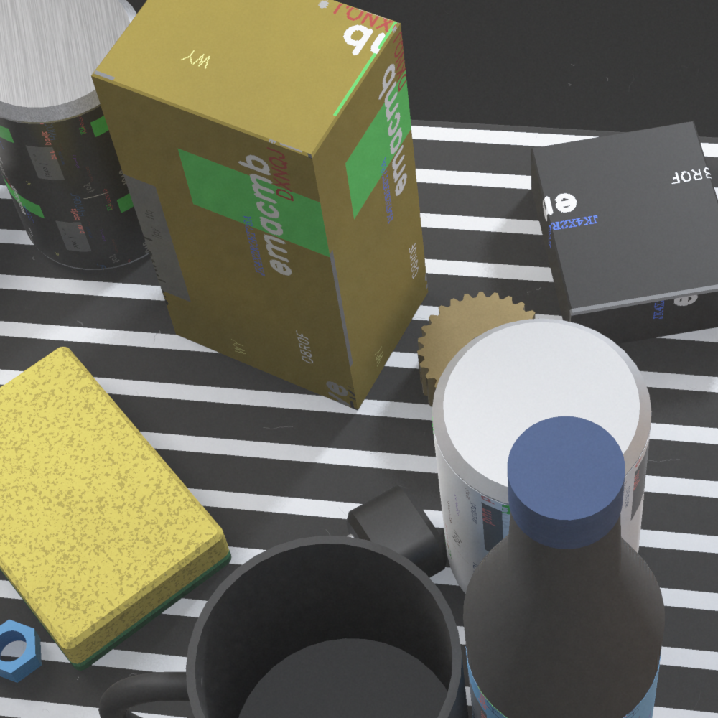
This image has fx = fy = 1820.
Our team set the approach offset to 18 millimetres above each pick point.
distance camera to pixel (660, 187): 754 millimetres
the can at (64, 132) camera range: 709 millimetres
